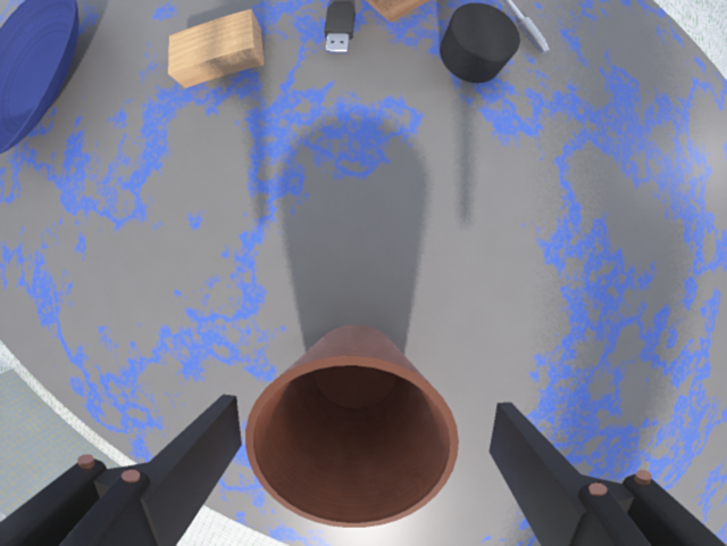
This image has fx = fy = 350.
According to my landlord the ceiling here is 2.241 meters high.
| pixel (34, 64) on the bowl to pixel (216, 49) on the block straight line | 0.205 meters |
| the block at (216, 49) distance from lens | 0.152 meters |
